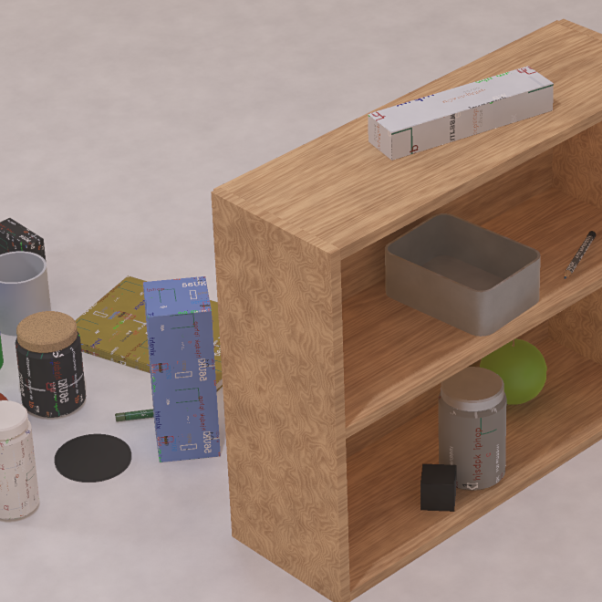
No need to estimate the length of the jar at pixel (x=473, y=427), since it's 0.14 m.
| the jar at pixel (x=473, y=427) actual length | 0.14 m. |
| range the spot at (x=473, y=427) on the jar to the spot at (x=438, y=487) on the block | 0.08 m. |
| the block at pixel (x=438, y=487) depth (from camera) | 2.71 m. |
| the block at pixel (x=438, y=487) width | 0.04 m. |
